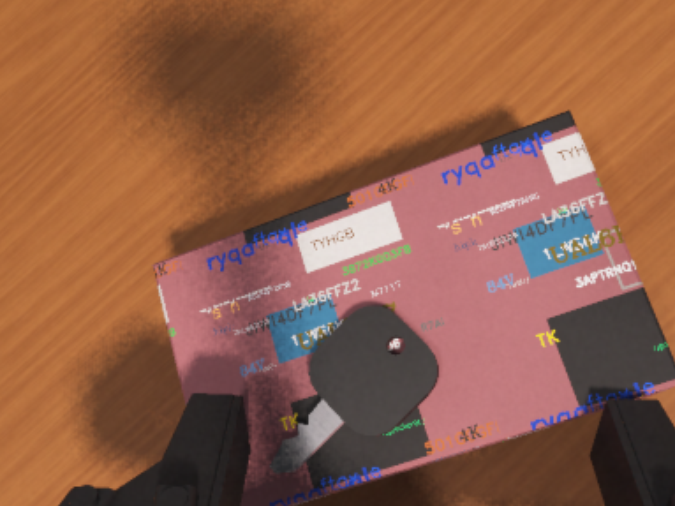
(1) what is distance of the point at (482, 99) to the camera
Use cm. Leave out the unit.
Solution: 20
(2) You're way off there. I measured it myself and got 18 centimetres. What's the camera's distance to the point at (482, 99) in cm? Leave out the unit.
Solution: 18
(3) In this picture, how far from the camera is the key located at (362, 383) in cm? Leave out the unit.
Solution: 13.2
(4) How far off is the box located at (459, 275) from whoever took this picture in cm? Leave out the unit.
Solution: 13.6
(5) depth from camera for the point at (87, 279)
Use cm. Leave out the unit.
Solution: 19.2
